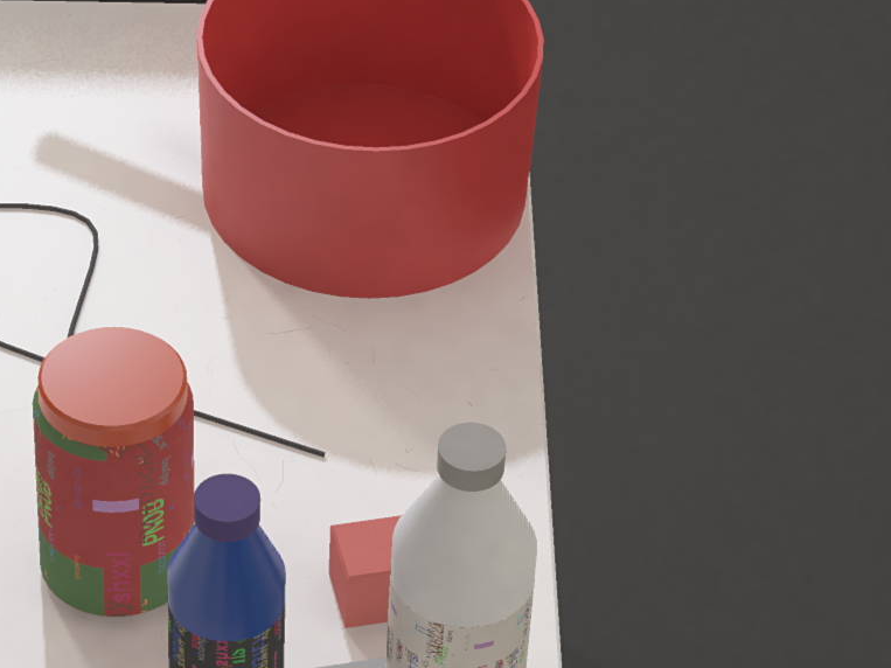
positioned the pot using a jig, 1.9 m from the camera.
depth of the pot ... 1.9 m
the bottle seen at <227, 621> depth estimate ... 1.4 m
